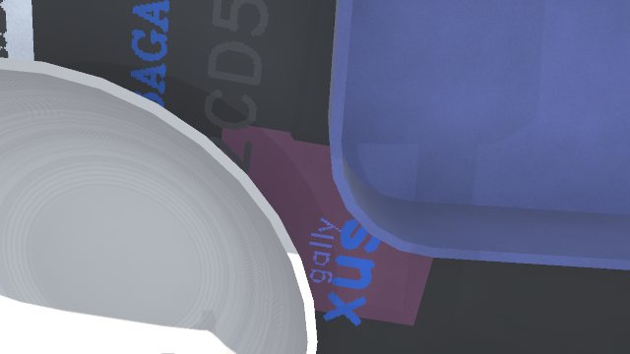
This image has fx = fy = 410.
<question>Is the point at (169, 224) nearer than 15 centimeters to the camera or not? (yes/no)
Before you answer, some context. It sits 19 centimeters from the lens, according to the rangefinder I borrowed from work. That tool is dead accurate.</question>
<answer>no</answer>
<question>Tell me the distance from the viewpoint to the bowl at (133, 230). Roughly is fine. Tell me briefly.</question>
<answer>The distance from the camera to the bowl at (133, 230) is 19 centimeters.</answer>
